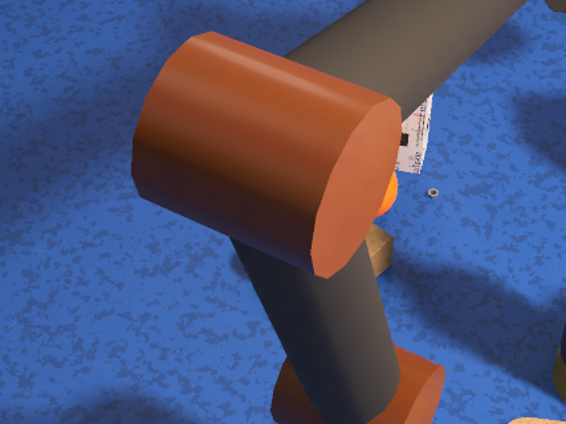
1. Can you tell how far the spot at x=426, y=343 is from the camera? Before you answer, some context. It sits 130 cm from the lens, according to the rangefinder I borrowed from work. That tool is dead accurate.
130 cm
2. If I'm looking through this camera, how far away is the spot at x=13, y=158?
approximately 149 cm
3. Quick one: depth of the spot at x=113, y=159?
approximately 148.9 cm
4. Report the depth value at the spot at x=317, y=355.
approximately 81.2 cm
